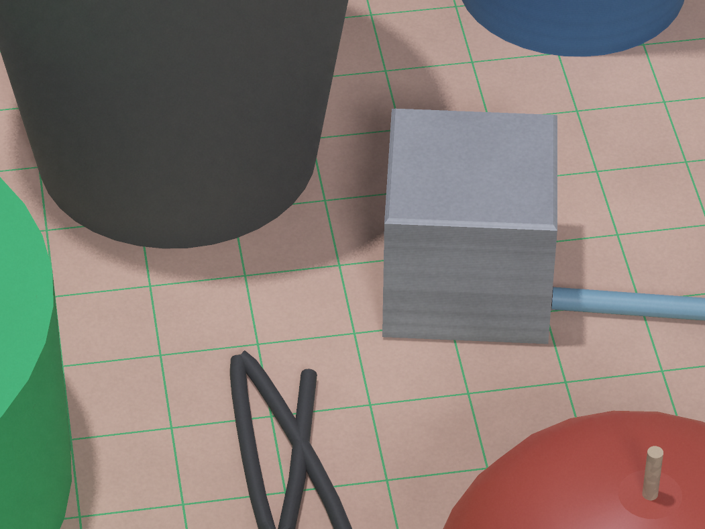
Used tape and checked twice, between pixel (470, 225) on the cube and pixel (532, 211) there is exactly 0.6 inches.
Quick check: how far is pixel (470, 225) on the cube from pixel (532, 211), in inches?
0.6 inches
